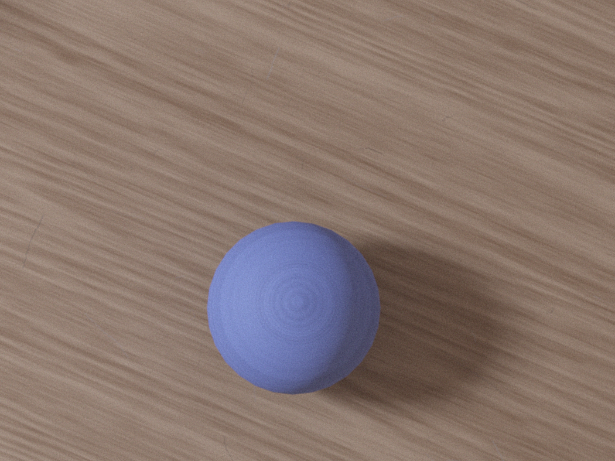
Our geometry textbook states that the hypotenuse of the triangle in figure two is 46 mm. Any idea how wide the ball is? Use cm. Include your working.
Depth ≈ 75.5 cm
Opposite edges: (232, 247), (354, 368)
Apparent span = √((354 − 232)² + (368 − 247)²) = 172 px
Focal length ≈ 2680 px
Actual span = depth × apparent span / focal length = 75.5 × 172 / 2680 = 4.8 cm
